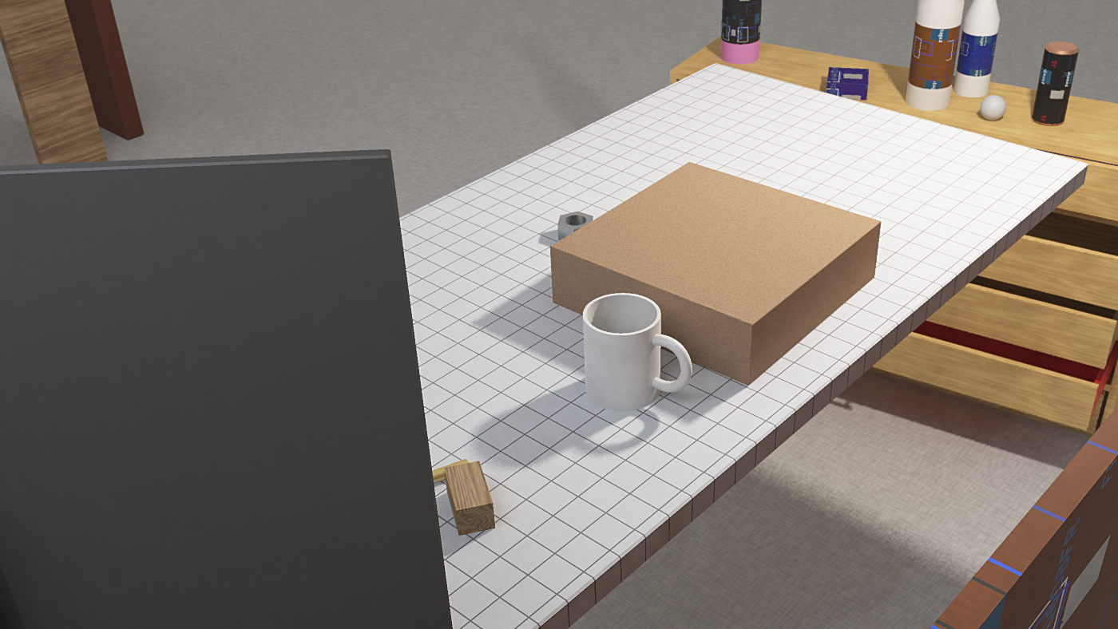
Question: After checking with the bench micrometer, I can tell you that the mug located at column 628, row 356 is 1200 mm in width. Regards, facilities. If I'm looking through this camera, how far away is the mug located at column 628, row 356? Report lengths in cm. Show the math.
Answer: 1200 mm can't be right, so I'll go by the picture.
Real size ≈ 9.0 cm
Opposite edges: (585, 353), (685, 349)
Size in pixels = √((685 - 585)² + (353 - 349)²) = 100 px
Focal length ≈ 1180 px
Depth = focal length × real size / size in pixels = 1180 × 9.0 / 100 = 106.2 cm
